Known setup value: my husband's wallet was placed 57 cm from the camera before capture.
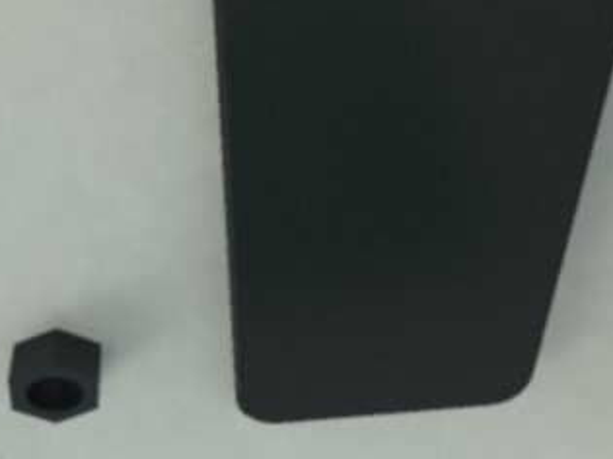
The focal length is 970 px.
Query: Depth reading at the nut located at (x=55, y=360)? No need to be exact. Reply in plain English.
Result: Around 22 cm.
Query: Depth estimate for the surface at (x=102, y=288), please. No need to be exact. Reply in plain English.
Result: It's about 22 cm away.
